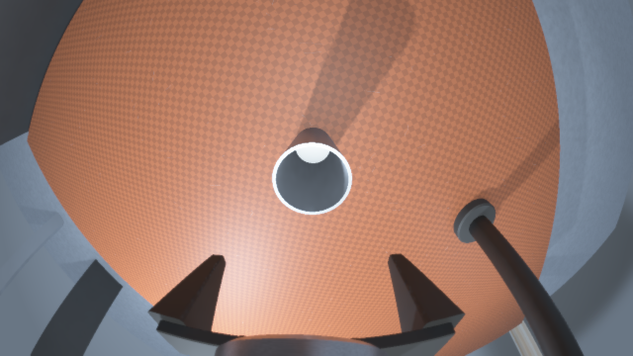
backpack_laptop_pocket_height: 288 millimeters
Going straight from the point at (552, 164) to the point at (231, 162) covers 628 millimeters.
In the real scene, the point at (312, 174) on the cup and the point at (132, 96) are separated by 305 millimeters, point to point.
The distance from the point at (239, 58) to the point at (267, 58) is 36 millimeters.
